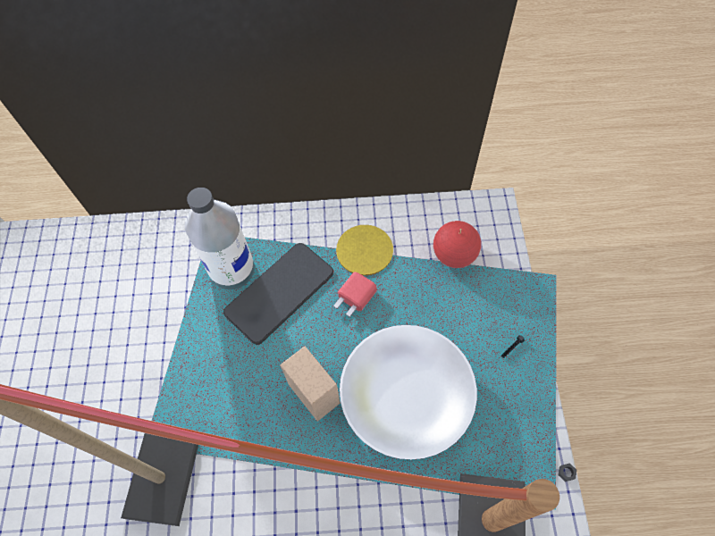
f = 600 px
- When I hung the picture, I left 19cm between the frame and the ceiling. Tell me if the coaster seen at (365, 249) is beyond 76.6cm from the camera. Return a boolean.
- true
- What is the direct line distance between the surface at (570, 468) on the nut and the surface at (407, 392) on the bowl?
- It's about 22.4cm.
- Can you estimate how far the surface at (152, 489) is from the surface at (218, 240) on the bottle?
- ~32.2cm
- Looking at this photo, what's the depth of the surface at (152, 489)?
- I'd estimate 74.9cm.
